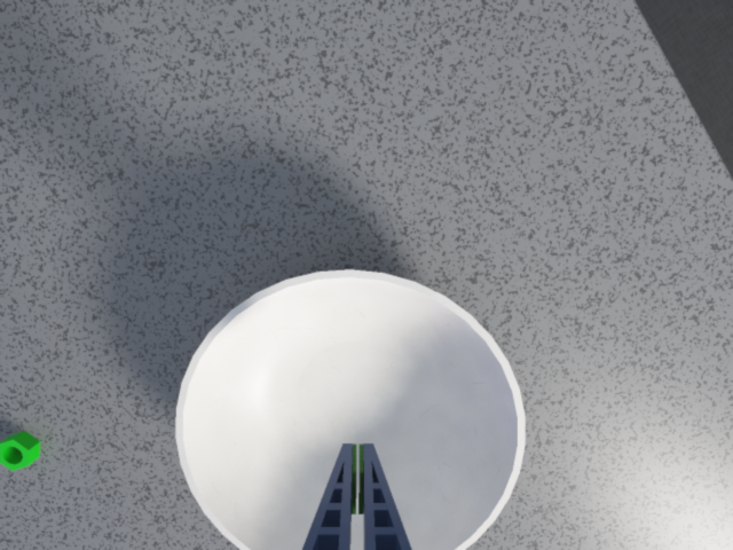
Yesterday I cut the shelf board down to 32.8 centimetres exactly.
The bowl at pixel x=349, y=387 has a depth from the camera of 22.2 centimetres.
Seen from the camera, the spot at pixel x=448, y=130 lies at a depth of 20 centimetres.
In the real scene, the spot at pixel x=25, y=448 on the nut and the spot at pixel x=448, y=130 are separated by 26.2 centimetres, point to point.
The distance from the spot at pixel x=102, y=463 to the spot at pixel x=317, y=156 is 19.8 centimetres.
